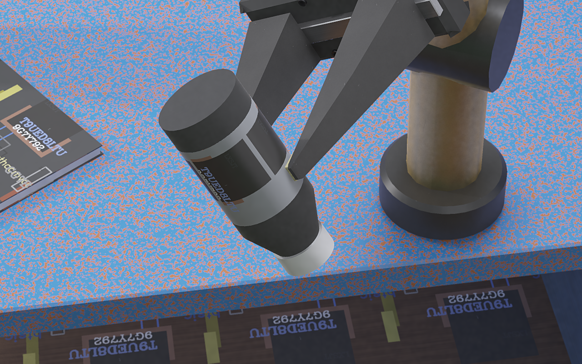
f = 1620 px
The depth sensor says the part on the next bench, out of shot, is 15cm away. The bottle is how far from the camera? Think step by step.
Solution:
Real size ~ 11.9 cm
Endpoints: (185, 83), (319, 266)
Size in pixels = sqrt((319 - 185)**2 + (266 - 83)**2) = 227 px
Distance from the camera = focal length * real size / size in pixels = 1620 * 11.9 / 227 = 84.9 cm
